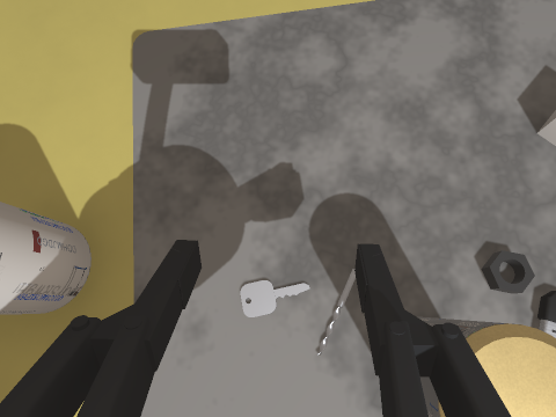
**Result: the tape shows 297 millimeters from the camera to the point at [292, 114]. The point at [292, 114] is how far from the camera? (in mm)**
297 millimetres

